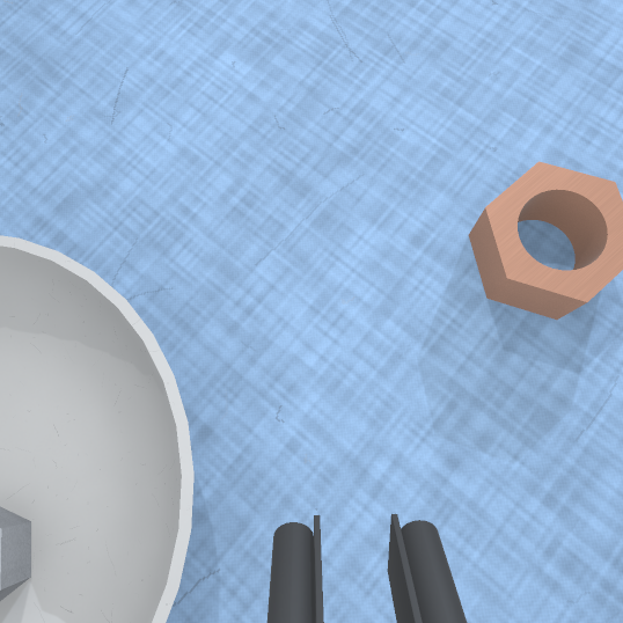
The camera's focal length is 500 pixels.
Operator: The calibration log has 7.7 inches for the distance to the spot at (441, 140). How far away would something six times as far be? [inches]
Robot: It works out to 46.2 inches.
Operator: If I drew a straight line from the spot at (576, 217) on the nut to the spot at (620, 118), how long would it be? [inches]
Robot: It comes to 2.2 inches.
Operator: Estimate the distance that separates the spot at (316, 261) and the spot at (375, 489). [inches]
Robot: It comes to 3.2 inches.
